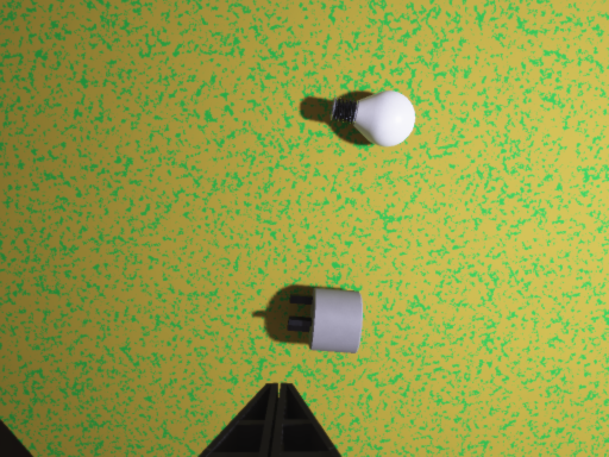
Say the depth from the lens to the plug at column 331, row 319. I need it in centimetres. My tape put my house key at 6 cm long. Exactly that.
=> 31 cm.
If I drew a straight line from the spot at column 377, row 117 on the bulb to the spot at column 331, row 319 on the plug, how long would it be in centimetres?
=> 14.2 cm.
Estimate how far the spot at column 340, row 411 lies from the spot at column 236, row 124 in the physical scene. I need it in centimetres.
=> 24.5 cm.
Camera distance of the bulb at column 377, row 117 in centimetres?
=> 29.3 cm.
